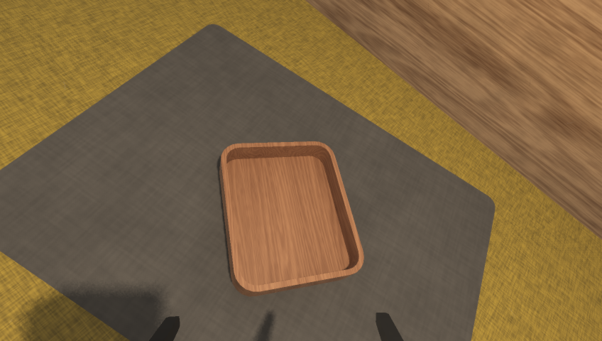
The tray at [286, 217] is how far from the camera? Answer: 38.8 centimeters.
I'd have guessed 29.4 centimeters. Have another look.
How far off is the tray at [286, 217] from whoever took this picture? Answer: About 38.8 centimeters from the camera.
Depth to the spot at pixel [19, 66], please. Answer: That's 39.3 centimeters.
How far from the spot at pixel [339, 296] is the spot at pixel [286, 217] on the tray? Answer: It comes to 10.8 centimeters.
